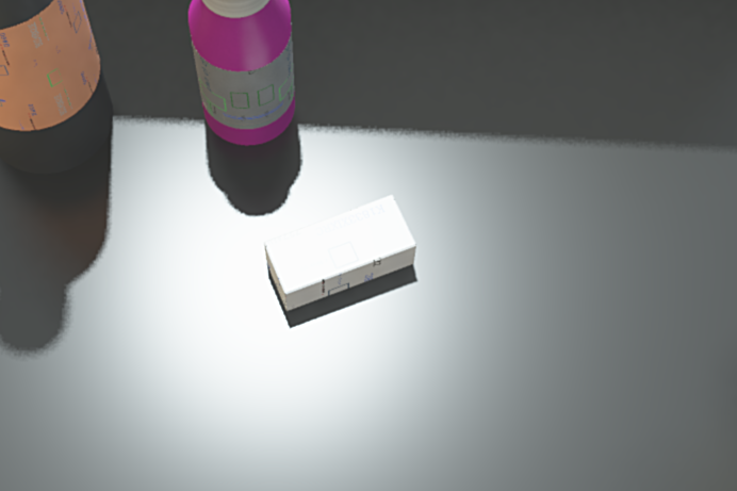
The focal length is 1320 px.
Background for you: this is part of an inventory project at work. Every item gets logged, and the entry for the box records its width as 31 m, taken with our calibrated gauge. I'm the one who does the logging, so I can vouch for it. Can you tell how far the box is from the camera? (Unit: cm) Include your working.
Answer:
31 m can't be right, so I'll go by the picture.
True span: about 3.1 cm
Endpoints: (328, 218), (353, 285)
Apparent span = sqrt((353 - 328)^2 + (285 - 218)^2) = 72 px
Depth = focal length * true span / apparent span = 1320 * 3.1 / 72 = 56.8 cm
